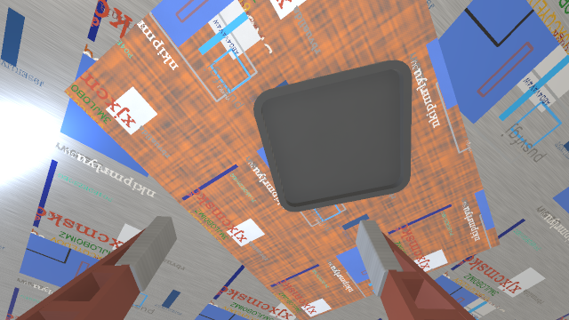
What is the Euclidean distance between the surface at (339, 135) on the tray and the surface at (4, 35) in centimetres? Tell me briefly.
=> Approximately 33.6 cm.
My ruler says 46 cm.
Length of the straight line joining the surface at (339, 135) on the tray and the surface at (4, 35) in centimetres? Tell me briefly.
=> It's 46 cm, as stated.
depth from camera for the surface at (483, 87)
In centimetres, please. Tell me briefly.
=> That's 30 cm.
